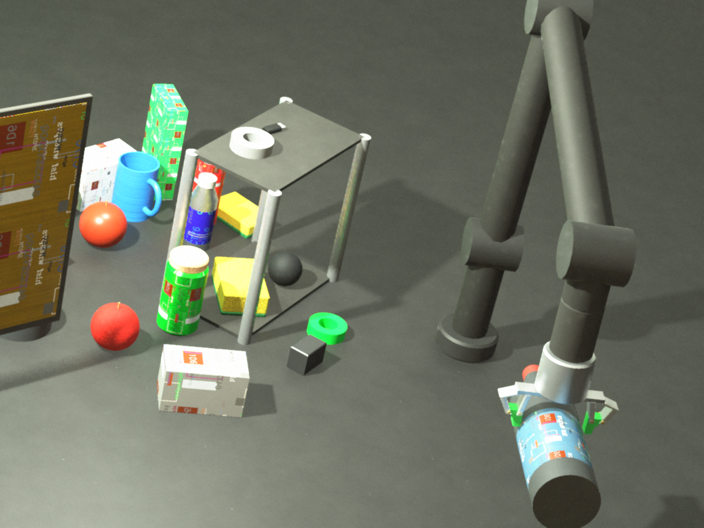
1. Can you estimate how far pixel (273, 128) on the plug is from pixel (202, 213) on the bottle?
0.23 m
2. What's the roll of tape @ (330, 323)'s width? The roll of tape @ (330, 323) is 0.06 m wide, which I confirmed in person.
0.06 m
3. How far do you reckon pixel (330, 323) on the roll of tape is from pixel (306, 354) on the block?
0.15 m
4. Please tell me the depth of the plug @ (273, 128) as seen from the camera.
3.22 m
